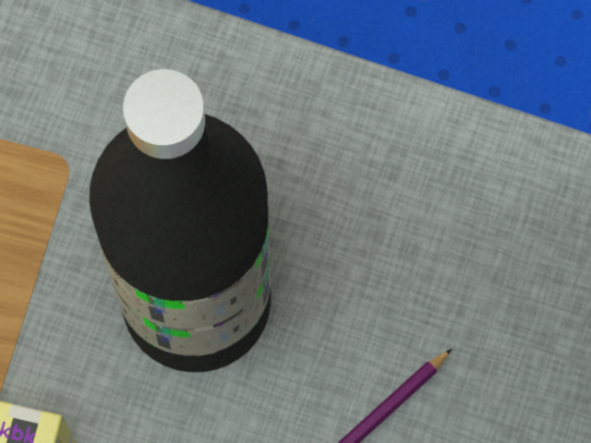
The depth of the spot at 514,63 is 194.7 cm.
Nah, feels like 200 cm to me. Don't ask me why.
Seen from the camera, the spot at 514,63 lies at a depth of 194.7 cm.
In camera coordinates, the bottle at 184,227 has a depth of 87.9 cm.
